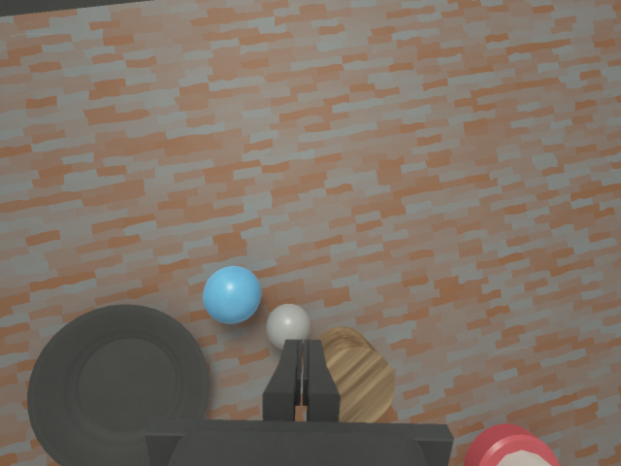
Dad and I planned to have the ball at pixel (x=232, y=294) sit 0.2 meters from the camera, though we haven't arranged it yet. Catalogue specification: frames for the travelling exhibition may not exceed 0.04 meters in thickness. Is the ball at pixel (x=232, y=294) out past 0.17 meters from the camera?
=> Yes
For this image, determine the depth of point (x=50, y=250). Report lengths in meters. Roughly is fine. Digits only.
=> 0.25
